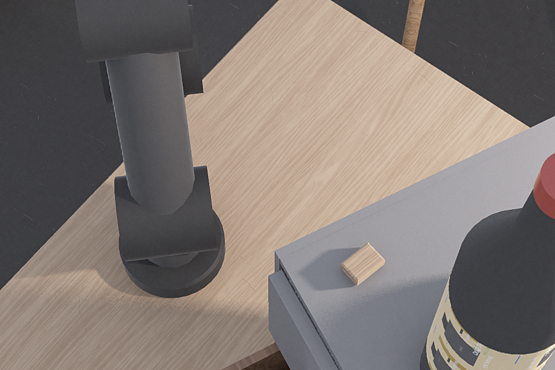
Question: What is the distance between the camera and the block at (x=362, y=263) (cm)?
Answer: 83.9 cm

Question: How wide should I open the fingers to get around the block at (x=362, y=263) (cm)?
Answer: 2 cm

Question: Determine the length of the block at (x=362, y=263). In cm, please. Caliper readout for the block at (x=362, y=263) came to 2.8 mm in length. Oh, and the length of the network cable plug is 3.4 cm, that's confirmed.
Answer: It looks closer to 2.8 cm, so I'd double-check that 2.8 mm.

